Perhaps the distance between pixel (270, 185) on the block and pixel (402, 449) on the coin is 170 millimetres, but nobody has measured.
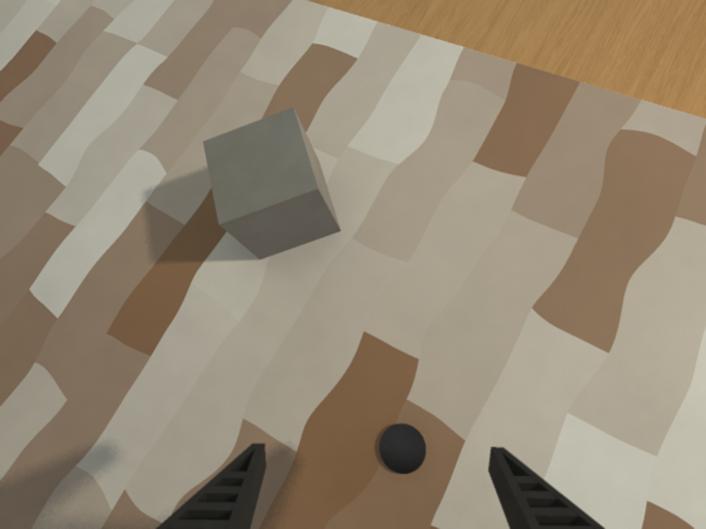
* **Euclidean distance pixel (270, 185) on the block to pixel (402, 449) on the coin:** 129 millimetres
